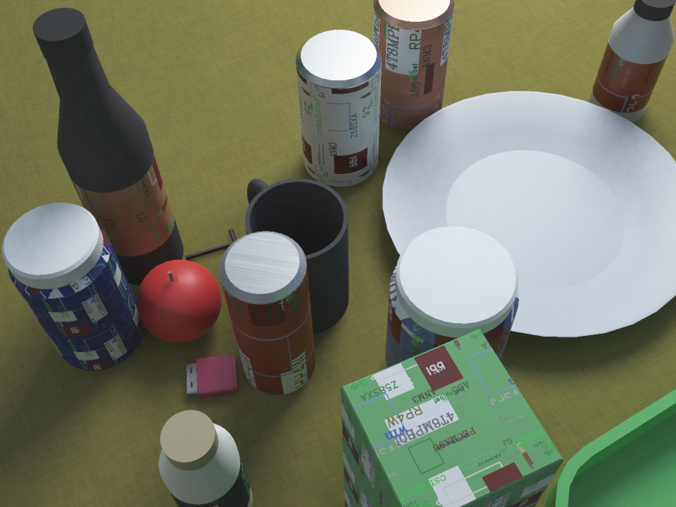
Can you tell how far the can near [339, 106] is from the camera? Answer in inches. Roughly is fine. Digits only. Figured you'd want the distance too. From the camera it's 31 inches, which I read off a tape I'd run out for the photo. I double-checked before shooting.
31
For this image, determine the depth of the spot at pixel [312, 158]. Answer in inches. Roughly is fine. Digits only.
34
